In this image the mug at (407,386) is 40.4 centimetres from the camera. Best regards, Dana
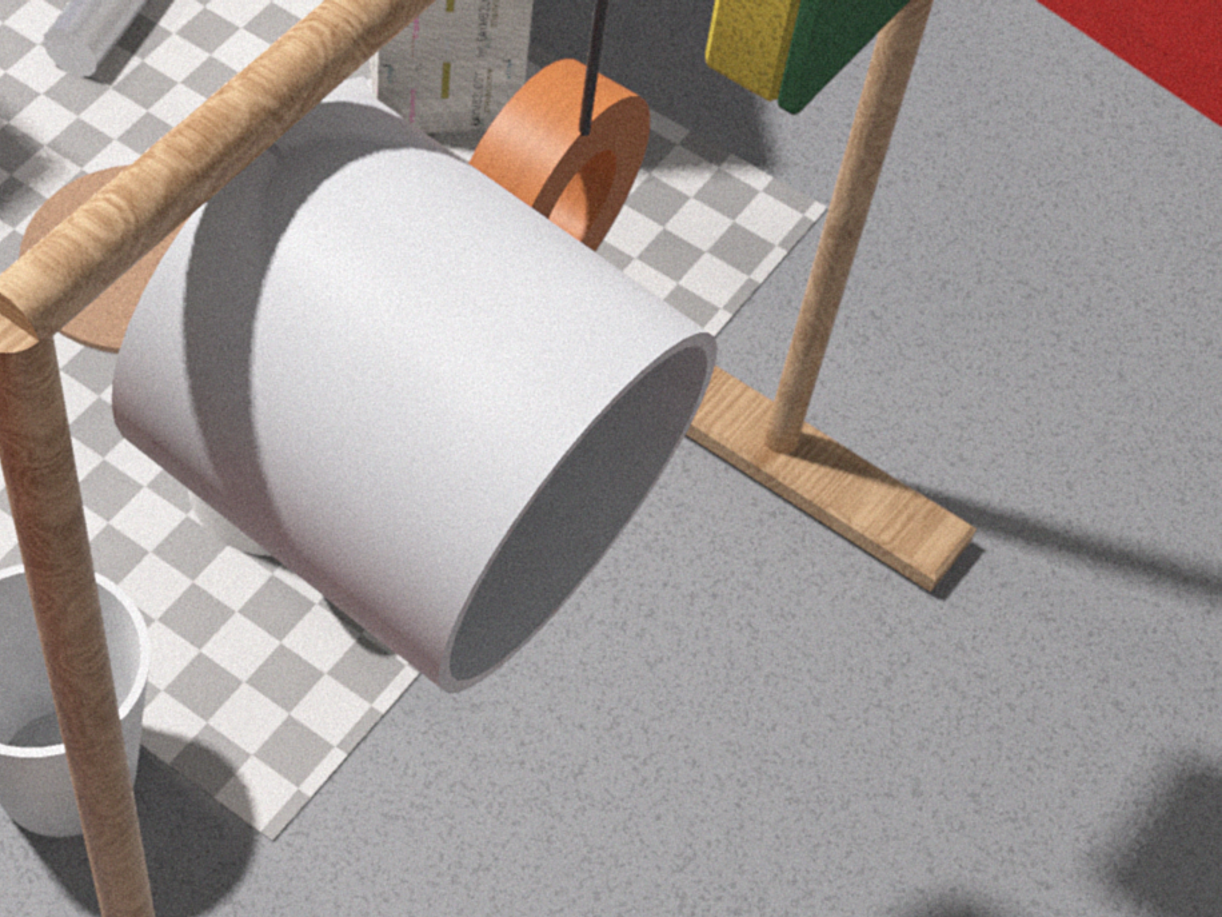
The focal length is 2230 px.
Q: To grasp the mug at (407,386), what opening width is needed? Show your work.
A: Depth ≈ 40.4 cm, as given
Edge pixels: (271, 554), (530, 208)
Size in the image = √((530 - 271)² + (554 - 208)²) = 432 px
Real size = depth × size in the image / focal length = 40.4 × 432 / 2230 = 7.8 cm
